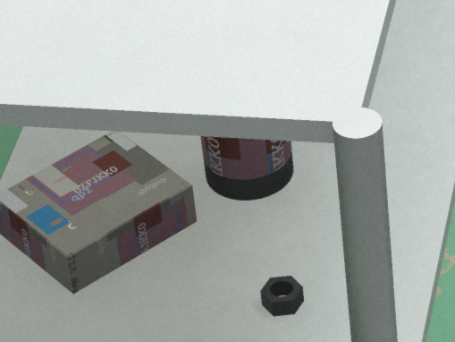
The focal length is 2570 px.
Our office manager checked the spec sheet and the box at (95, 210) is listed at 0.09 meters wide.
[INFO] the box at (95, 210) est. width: 0.09 meters
